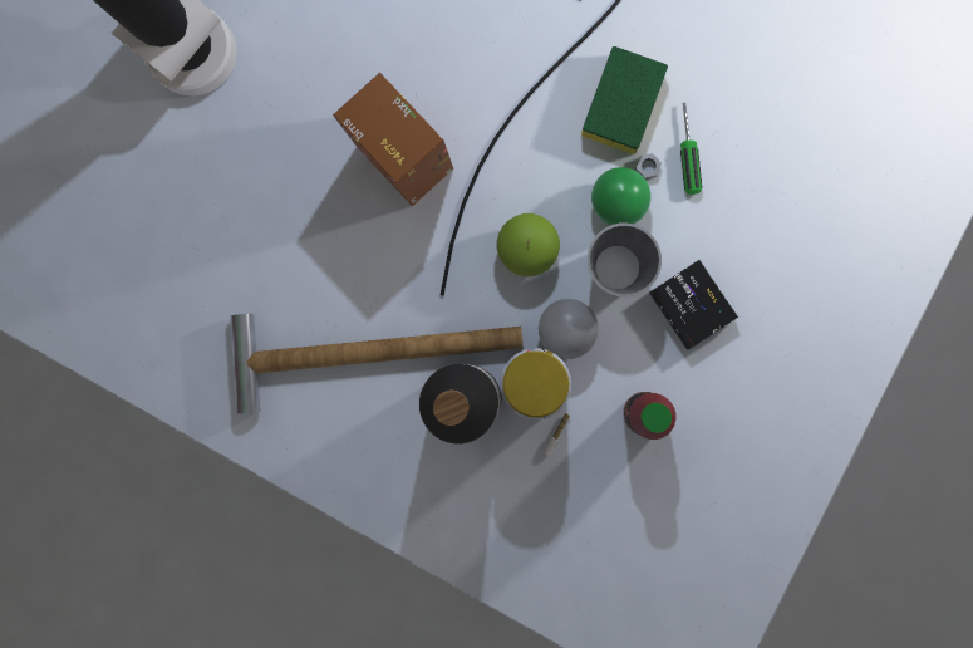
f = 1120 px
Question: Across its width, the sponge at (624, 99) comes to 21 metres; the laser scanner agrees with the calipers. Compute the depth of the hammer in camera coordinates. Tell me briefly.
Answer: Maybe 1.24 metres.

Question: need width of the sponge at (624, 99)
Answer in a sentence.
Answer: About 0.07 metres, going by the photo. Is 21 metres a typo?

